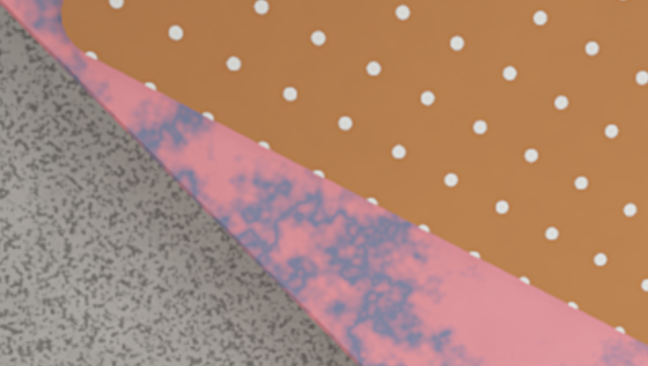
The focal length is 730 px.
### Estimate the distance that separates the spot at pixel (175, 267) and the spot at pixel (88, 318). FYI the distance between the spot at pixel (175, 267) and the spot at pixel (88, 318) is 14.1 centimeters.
14.1 centimeters

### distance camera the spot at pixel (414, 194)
26.5 centimeters

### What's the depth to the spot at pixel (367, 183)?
26.5 centimeters

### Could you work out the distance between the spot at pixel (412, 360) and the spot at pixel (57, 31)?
17.3 centimeters

